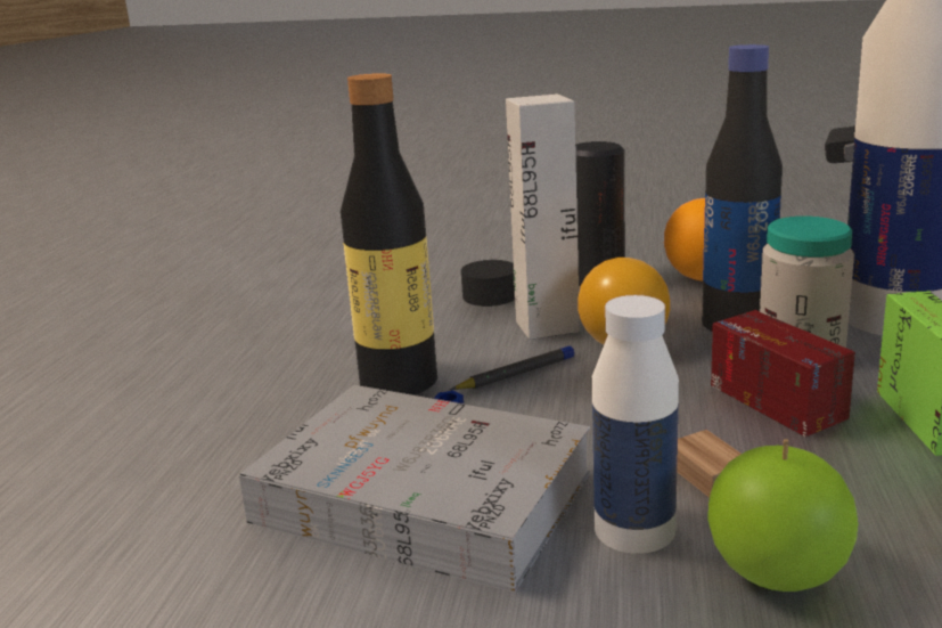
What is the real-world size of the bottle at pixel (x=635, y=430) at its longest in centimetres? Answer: About 13.9 centimetres.
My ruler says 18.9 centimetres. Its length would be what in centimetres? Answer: It's 18.9 centimetres long.
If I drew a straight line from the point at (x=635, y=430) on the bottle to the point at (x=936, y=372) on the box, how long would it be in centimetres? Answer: 29.7 centimetres
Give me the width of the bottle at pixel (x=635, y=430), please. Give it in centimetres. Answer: 5.9 centimetres
